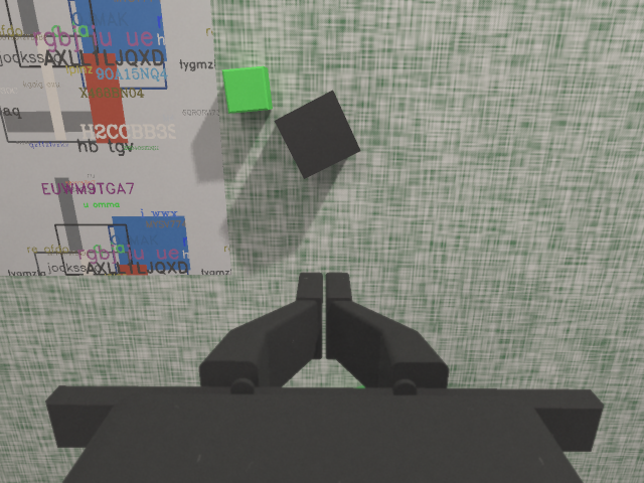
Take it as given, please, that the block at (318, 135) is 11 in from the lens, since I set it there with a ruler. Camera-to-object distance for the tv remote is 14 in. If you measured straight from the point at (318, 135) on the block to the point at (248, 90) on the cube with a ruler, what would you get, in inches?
Straight line: 2 in.
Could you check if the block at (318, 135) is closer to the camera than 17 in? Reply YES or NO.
YES
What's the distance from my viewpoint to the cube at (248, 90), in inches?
Depth: 11 in.
